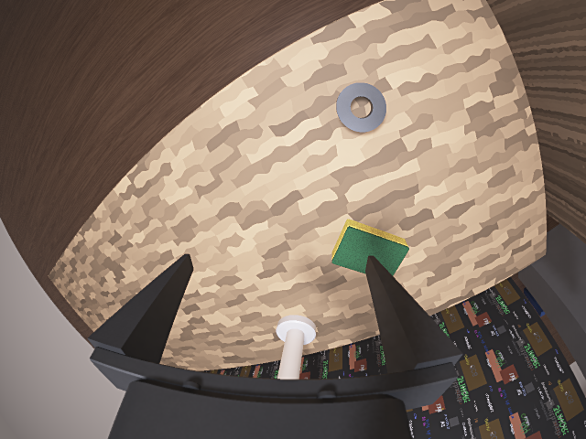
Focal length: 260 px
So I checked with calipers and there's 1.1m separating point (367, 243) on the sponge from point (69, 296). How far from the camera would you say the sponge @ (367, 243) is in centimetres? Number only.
39.6
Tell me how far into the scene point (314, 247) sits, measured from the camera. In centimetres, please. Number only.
45
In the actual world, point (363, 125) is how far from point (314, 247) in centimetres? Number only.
22.4
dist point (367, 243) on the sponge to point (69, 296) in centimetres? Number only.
110
